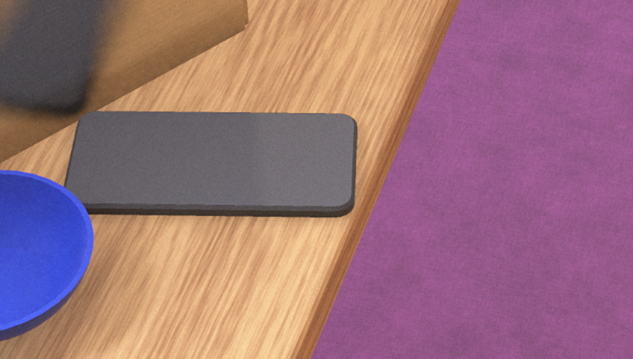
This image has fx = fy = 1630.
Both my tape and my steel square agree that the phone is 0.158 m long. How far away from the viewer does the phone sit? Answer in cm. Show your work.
Real size = 15.8 cm, as given
Endpoints: (69, 162), (355, 165)
Size in the image = √((355 - 69)² + (165 - 162)²) = 286 px
Depth = focal length · real size / size in the image = 1630 · 15.8 / 286 = 90.0 cm
